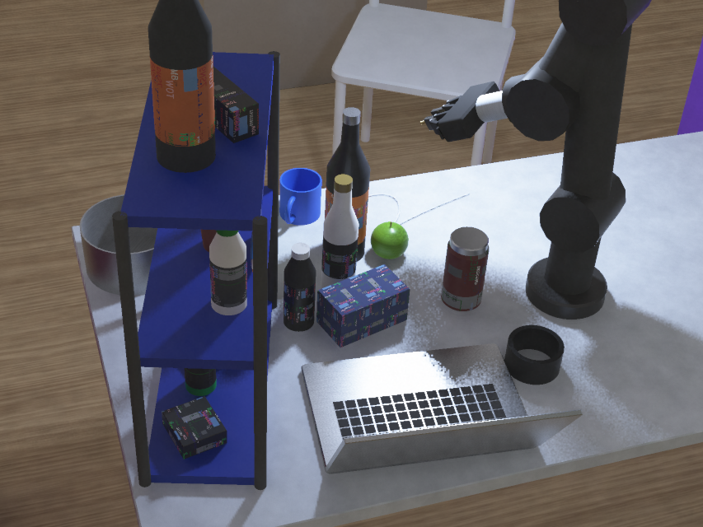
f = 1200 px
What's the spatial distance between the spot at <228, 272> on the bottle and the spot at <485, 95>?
Approx. 0.6 m
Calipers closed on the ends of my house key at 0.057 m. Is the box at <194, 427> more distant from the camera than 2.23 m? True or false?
False
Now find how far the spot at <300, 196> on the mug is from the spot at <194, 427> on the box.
Approx. 0.58 m
